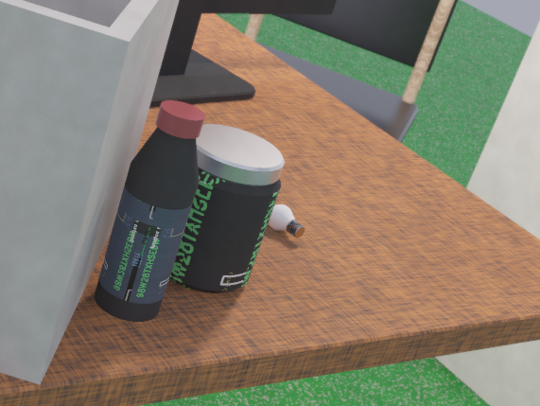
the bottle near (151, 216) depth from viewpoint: 68.8 cm
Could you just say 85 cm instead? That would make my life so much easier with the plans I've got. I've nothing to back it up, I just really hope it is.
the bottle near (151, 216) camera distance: 68.8 cm
